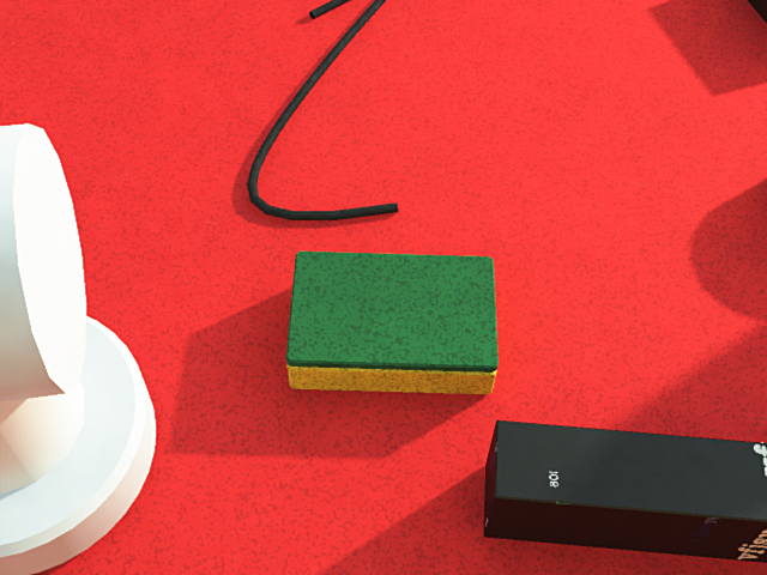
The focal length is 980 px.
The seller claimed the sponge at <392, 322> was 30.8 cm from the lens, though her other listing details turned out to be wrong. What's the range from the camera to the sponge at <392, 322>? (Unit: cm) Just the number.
49.7
